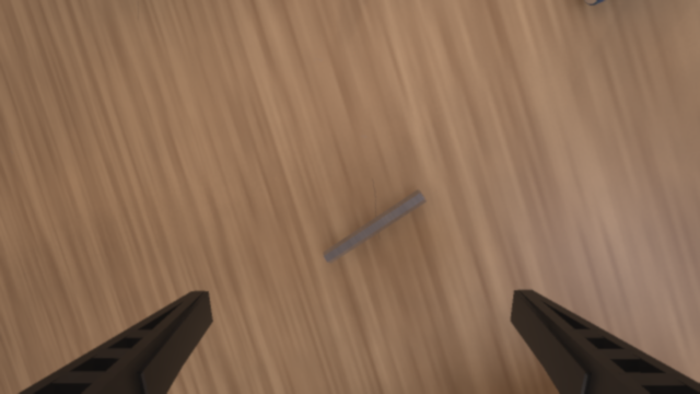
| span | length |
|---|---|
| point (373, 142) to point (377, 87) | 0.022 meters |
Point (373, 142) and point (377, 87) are 0.022 meters apart.
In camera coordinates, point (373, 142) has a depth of 0.134 meters.
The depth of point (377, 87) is 0.131 meters.
